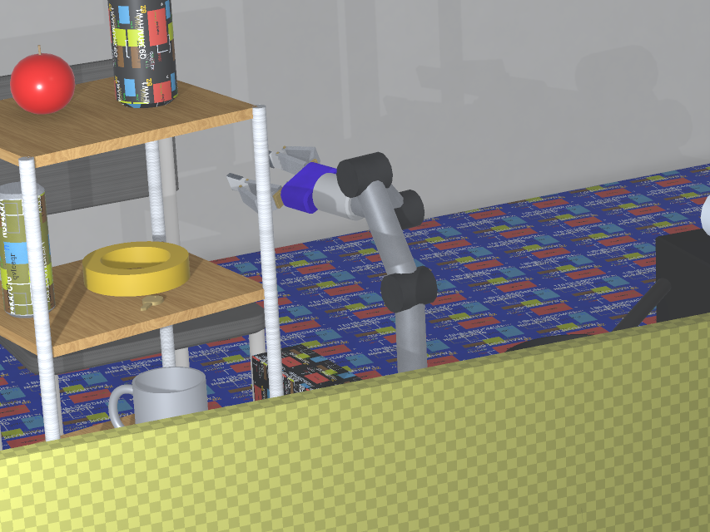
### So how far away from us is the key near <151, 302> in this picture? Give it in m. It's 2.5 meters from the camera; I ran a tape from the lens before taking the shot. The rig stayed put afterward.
2.5 meters.

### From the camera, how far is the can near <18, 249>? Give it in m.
2.46 meters.

